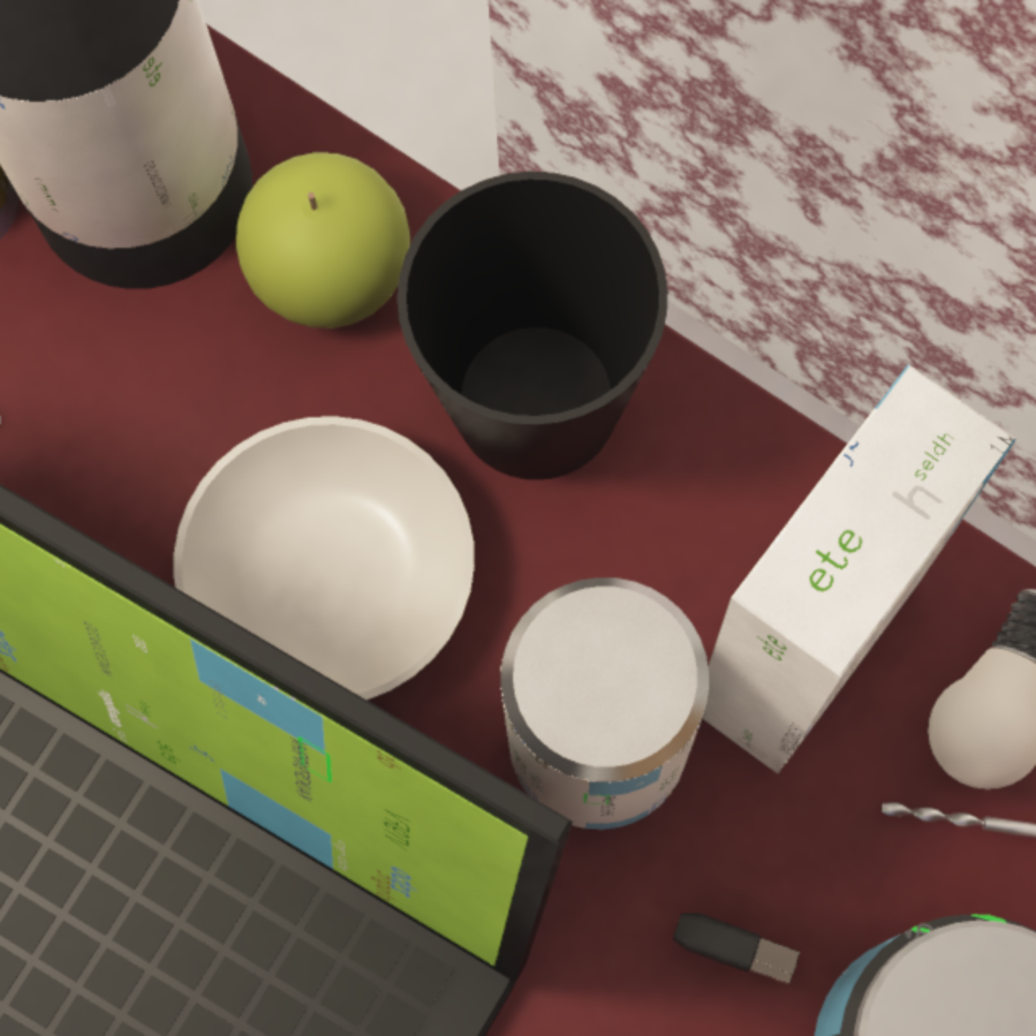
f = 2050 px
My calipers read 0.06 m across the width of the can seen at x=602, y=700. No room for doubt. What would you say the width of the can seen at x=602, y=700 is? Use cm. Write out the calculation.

Real size = 6.0 cm, as given
No estimate is needed, so the answer is 6.0 cm.
